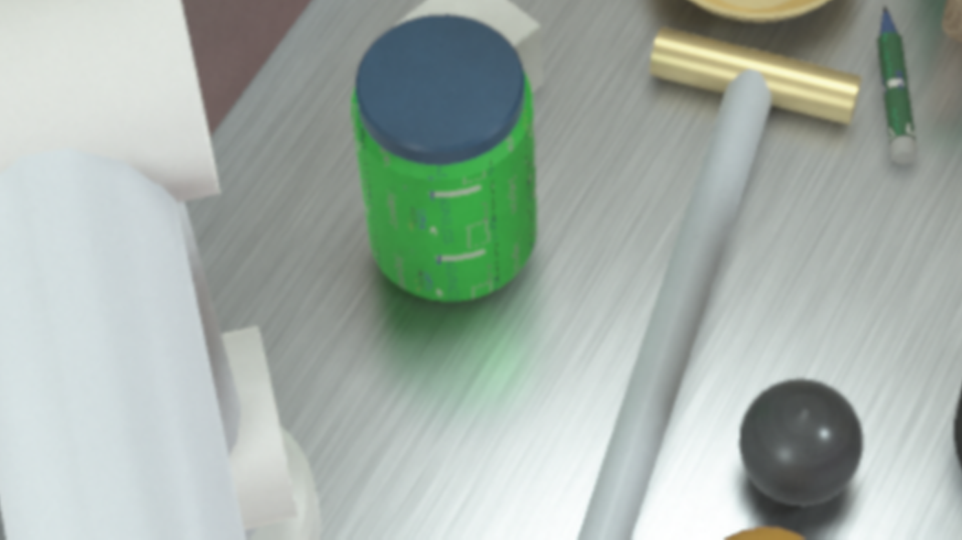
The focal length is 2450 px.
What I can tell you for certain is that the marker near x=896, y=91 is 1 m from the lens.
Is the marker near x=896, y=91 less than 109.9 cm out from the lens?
Yes.
